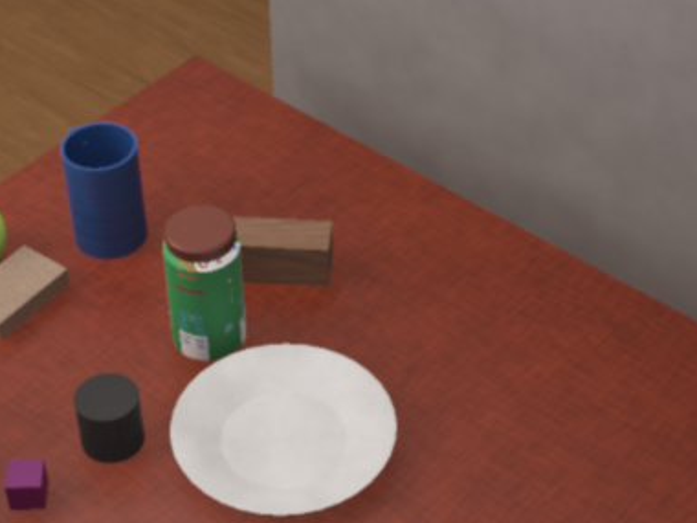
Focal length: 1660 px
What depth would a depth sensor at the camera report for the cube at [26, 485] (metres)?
1.28 m

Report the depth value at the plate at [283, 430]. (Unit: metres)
1.35 m

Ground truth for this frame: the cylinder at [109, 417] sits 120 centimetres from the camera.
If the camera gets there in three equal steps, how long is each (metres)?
0.4 m

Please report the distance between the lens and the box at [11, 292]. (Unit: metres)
1.34 m

